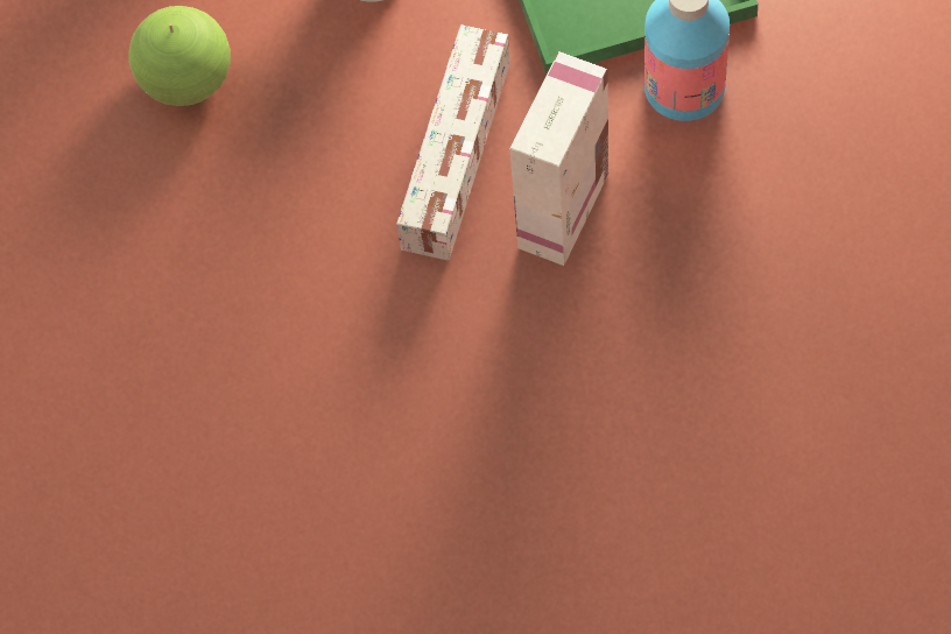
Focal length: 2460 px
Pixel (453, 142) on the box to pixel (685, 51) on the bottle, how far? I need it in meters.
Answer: 0.19 m
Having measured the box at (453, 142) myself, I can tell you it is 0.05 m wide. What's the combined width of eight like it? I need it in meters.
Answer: 0.4 m
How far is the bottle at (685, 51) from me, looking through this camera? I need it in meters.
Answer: 2.04 m
